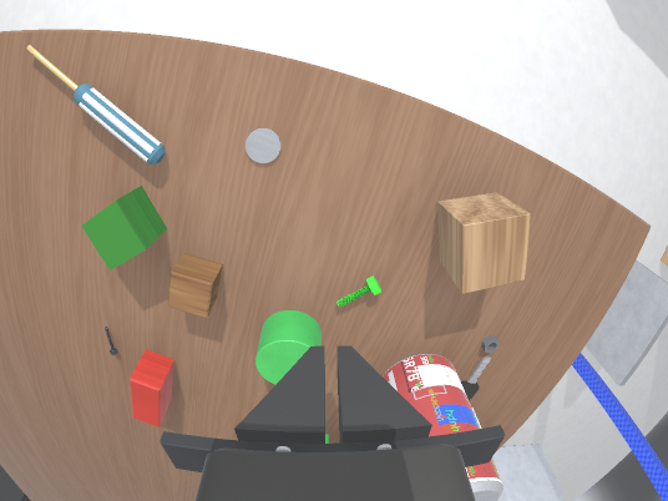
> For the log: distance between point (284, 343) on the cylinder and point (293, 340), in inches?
0.2 in
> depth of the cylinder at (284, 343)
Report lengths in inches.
7.9 in
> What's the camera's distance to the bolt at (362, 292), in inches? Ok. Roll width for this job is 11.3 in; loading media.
8.6 in
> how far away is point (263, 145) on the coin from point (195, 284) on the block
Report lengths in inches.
3.6 in
